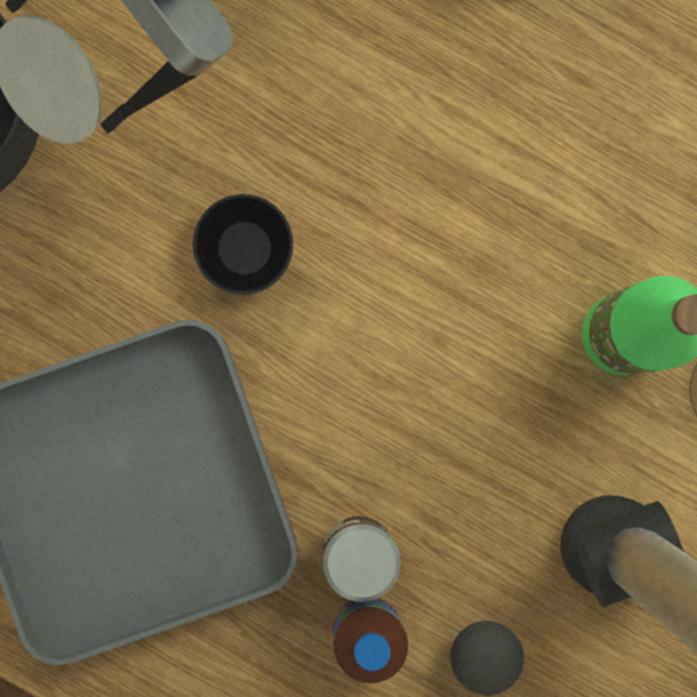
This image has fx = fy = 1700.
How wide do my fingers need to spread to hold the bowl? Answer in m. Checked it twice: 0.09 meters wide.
0.09 meters

